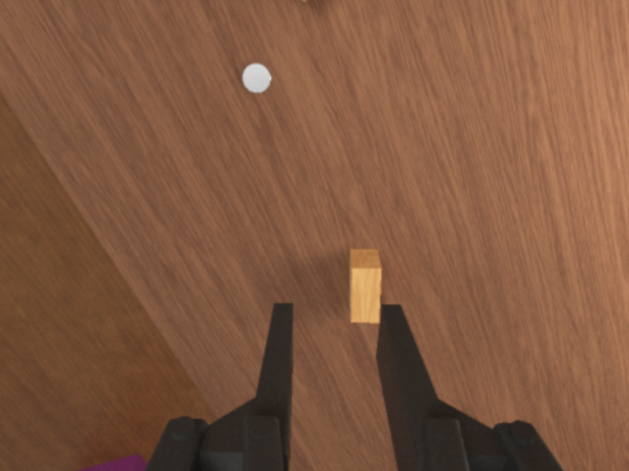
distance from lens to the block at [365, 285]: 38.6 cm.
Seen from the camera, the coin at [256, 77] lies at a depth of 35.2 cm.
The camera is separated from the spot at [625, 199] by 38.6 cm.
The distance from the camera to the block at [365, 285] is 38.6 cm.
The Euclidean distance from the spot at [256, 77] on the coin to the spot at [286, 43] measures 3.3 cm.
